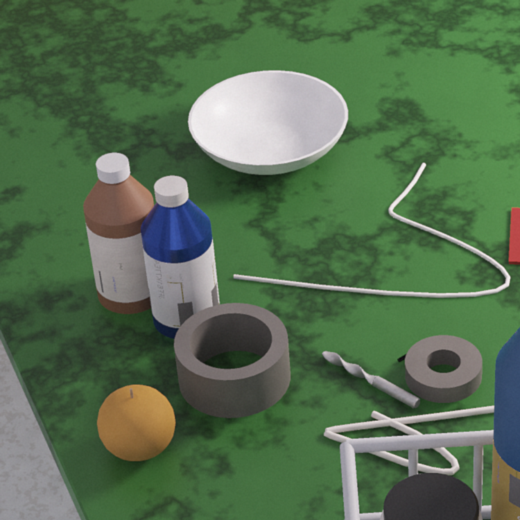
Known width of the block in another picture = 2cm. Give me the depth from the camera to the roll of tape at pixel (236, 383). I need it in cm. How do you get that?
True span ≈ 10.2 cm
Edge pixels: (177, 366), (288, 354)
Span in pixels = √((288 - 177)² + (366 - 354)²) = 112 px
Focal length ≈ 1860 px
Depth = focal length · true span / span in pixels = 1860 · 10.2 / 112 = 169.4 cm
